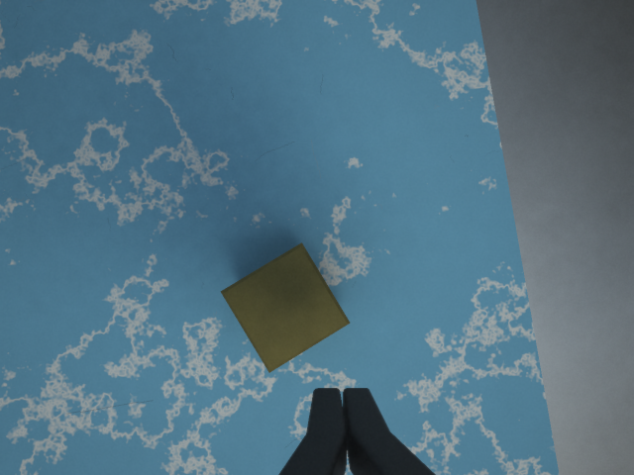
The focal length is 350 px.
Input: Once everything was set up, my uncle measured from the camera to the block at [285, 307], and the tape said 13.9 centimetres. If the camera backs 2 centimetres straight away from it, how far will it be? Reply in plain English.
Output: That would be 15.9 centimetres.
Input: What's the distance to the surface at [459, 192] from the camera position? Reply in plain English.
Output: The surface at [459, 192] has a depth from the camera of 18.2 centimetres.
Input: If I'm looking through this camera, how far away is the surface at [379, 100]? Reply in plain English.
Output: The camera is separated from the surface at [379, 100] by 18.1 centimetres.
